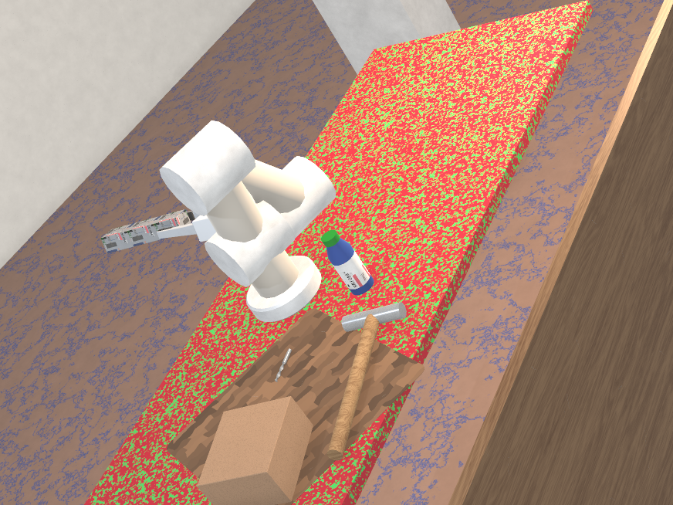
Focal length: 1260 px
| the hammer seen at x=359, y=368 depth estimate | 6.6 feet |
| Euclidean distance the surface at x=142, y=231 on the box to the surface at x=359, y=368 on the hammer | 2.4 feet |
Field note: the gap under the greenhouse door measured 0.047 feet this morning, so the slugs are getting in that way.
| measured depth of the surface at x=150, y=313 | 14 feet |
